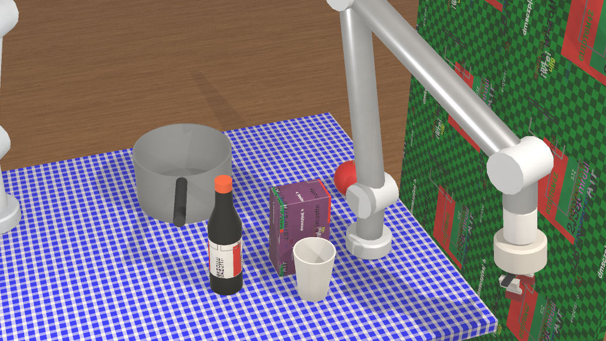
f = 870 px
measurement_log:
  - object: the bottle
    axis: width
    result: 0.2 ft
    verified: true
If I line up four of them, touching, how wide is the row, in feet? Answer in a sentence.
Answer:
It works out to 0.8 ft.
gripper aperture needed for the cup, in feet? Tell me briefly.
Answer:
0.2 ft
